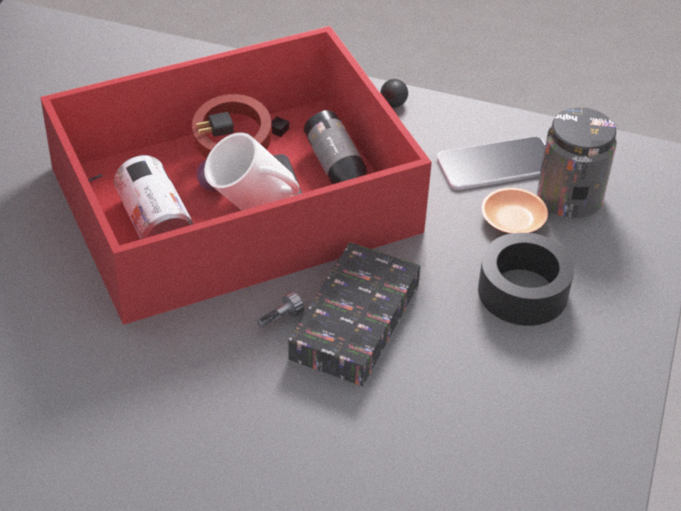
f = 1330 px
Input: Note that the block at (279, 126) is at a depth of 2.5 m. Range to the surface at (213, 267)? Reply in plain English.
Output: It's 2.2 m away.
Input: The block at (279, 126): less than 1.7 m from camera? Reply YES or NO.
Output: NO
